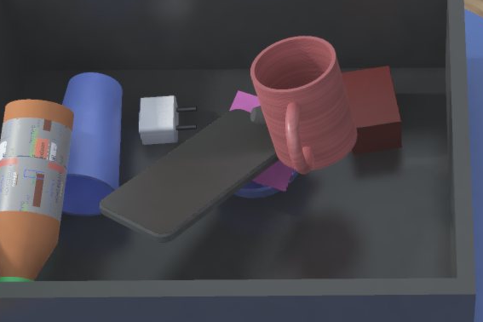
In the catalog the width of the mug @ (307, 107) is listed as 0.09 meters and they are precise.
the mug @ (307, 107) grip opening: 0.09 meters
